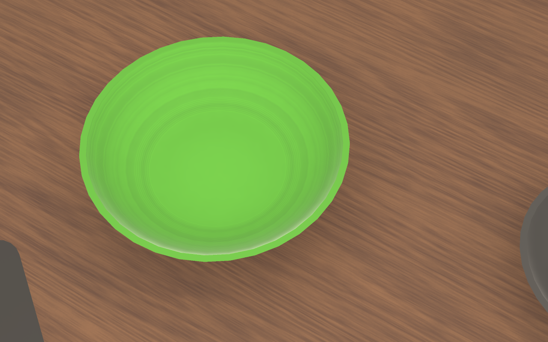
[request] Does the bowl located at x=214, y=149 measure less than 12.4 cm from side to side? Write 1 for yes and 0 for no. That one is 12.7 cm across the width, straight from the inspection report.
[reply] 0
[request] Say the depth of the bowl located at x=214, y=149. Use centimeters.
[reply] 42.9 cm
